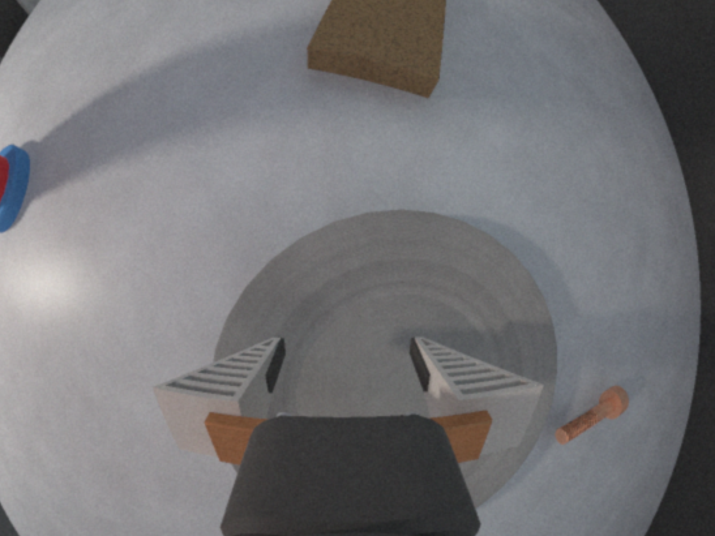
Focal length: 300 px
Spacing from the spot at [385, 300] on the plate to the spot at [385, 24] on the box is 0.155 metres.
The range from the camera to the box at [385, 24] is 0.13 metres.
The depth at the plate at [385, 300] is 0.135 metres.
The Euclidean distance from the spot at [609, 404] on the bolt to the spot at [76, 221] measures 0.359 metres.
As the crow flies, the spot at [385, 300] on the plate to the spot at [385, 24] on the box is 0.155 metres.
